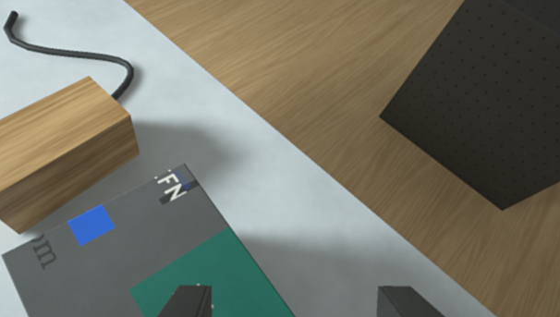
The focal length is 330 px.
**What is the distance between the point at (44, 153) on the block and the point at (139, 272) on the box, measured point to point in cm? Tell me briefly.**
Looks like 11.6 cm.

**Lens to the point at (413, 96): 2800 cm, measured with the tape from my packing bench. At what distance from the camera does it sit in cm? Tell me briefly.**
Roughly 125.2 cm. The 2800 cm figure must have the wrong number or unit.

